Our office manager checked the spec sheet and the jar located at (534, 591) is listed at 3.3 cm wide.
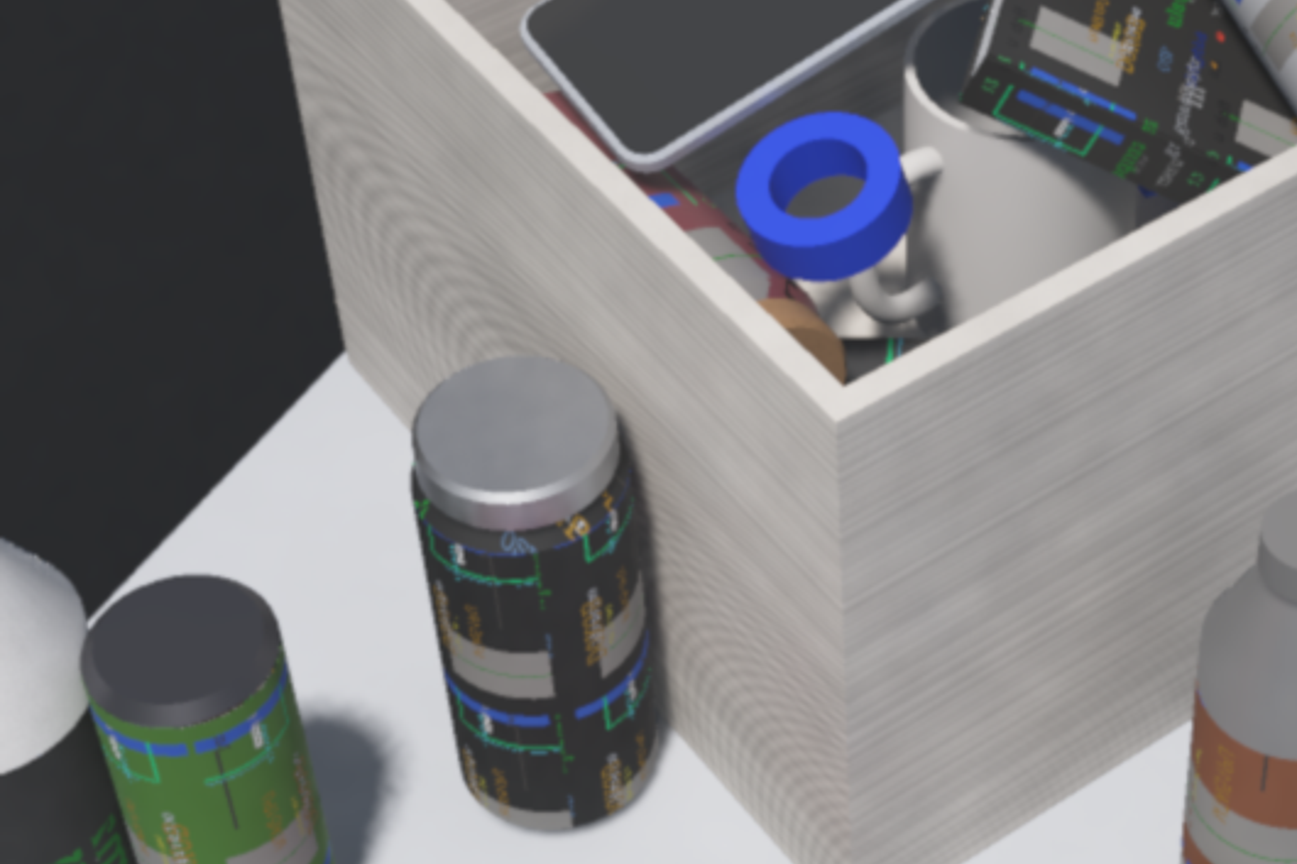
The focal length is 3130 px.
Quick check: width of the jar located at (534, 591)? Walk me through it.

Physical size ≈ 3.3 cm (as stated)
No estimate is needed, so the answer is 3.3 cm.
